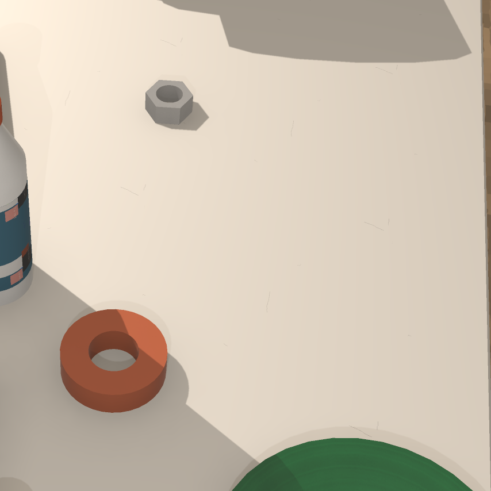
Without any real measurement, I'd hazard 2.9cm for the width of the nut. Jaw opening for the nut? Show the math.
Distance ≈ 92.9 cm
Endpoints: (145, 100), (192, 103)
Span in pixels = √((192 − 145)² + (103 − 100)²) = 47 px
Focal length ≈ 1200 px
Physical span = distance × span in pixels ÷ focal length = 92.9 × 47 ÷ 1200 = 3.6 cm
